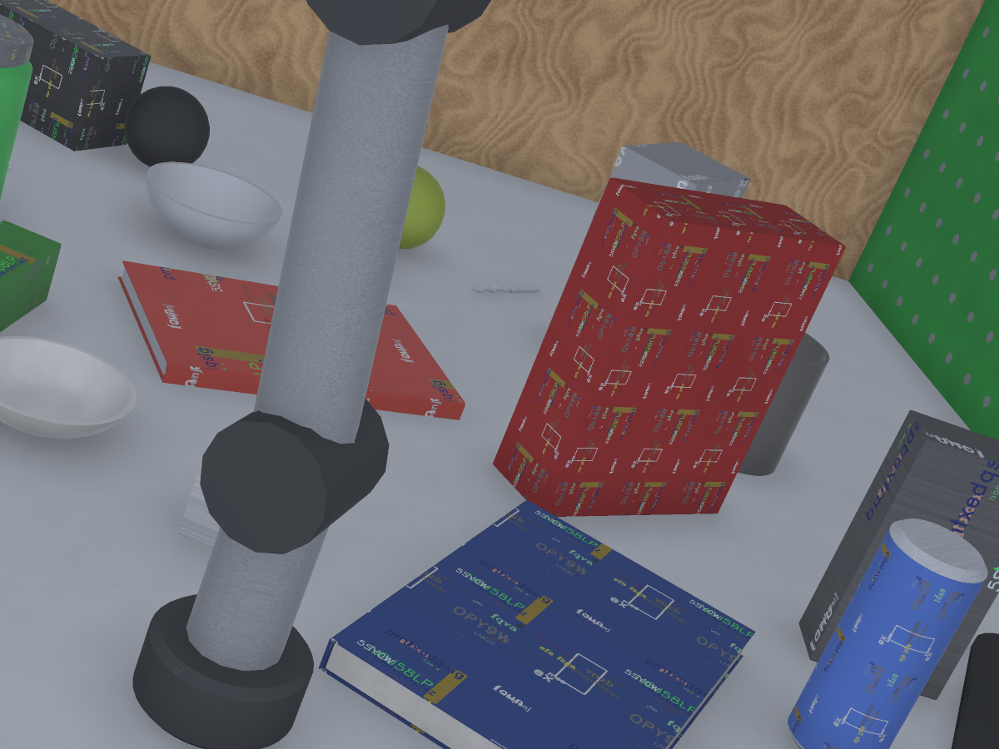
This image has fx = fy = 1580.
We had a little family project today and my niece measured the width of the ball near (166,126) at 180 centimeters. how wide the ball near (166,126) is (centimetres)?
About 6.5 centimeters, going by the photo. Is 180 centimeters a typo?
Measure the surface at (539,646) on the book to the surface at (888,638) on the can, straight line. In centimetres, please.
17.6 centimeters
